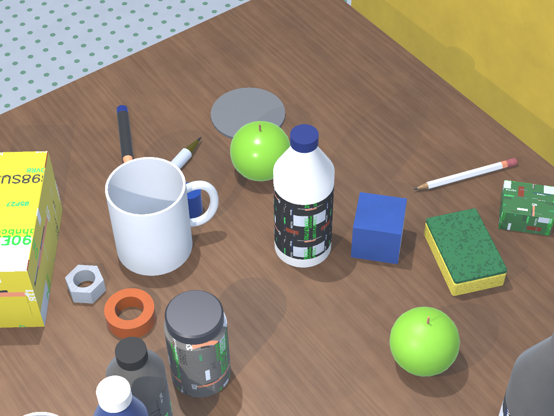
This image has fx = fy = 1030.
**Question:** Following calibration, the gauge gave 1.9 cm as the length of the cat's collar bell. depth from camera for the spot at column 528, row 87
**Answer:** 142.5 cm

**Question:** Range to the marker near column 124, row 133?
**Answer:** 132.7 cm

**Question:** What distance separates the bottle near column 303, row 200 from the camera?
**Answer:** 111.2 cm

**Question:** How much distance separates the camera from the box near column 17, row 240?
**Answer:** 109.8 cm

